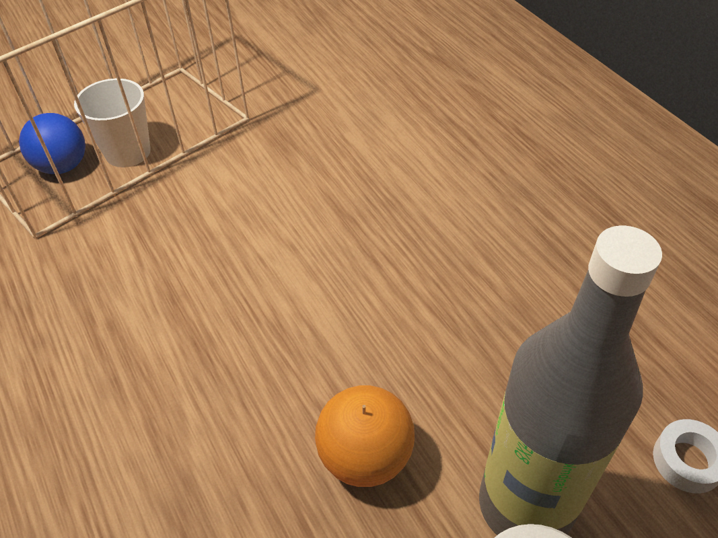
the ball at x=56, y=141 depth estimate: 77.4 cm
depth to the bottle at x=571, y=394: 38.8 cm
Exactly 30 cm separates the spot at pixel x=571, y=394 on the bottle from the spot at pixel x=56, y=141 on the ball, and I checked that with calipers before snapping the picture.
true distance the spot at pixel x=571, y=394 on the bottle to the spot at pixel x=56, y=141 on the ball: 30 cm
